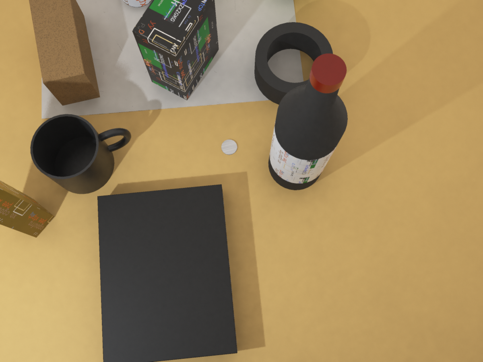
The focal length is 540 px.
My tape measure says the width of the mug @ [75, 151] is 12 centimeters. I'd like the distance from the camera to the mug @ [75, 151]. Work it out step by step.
Actual span ≈ 12.0 cm (from the question)
Opposite edges: (37, 128), (113, 168)
Span in pixels = √((113 - 37)² + (168 - 128)²) = 86 px
Depth = focal length · actual span / span in pixels = 540 · 12.0 / 86 = 75.3 cm
